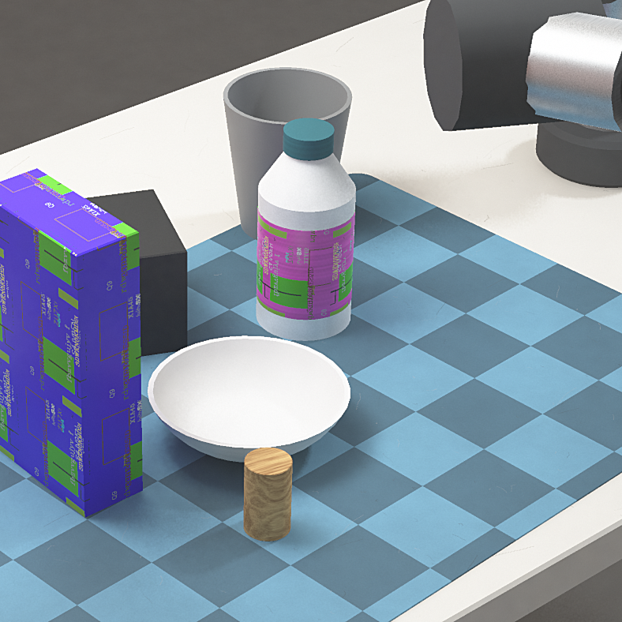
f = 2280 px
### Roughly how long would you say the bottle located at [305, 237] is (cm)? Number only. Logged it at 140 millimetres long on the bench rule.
14

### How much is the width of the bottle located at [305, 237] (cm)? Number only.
5.9

